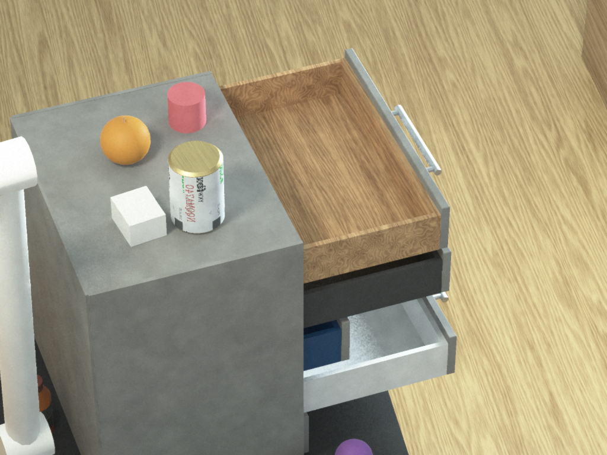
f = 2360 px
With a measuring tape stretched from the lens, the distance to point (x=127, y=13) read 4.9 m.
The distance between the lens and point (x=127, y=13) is 4.9 m.
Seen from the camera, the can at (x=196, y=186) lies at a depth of 2.86 m.
